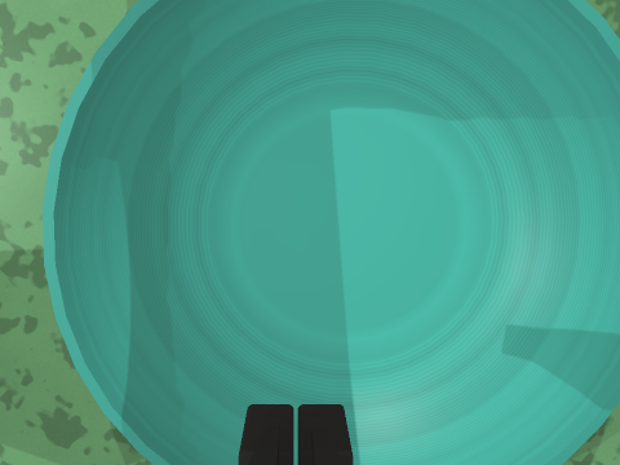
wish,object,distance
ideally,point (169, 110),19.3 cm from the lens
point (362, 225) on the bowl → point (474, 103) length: 5.1 cm
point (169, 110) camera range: 18.8 cm
